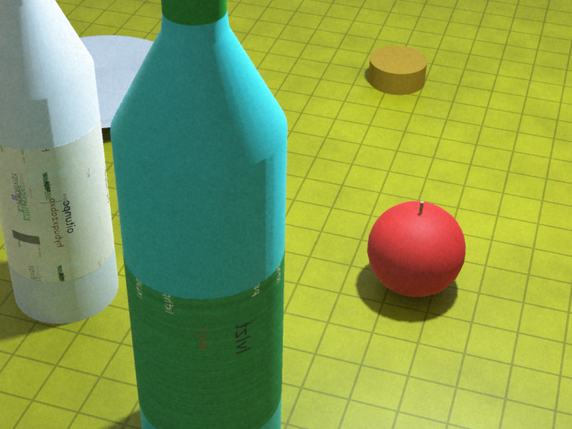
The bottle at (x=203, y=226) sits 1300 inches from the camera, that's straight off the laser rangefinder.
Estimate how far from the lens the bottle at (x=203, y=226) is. Roughly 19.3 inches. The 1300 inches figure must have the wrong number or unit.
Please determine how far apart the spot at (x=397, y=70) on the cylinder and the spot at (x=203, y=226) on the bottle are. 20.6 inches or so.
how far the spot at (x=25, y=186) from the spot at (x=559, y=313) They're about 15.3 inches apart.
